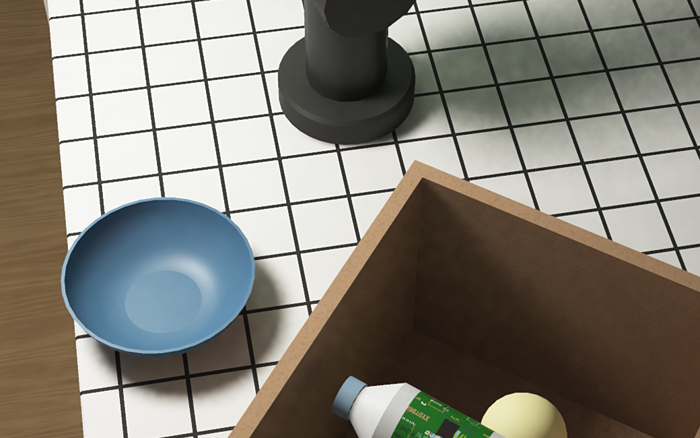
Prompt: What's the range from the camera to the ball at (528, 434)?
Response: 109.5 cm

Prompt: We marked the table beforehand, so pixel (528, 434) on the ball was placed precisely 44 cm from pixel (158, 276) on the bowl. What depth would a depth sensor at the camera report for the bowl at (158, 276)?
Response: 139.4 cm

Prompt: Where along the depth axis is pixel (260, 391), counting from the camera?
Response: 106.1 cm

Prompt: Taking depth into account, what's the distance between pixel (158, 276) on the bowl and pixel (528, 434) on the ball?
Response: 44 cm

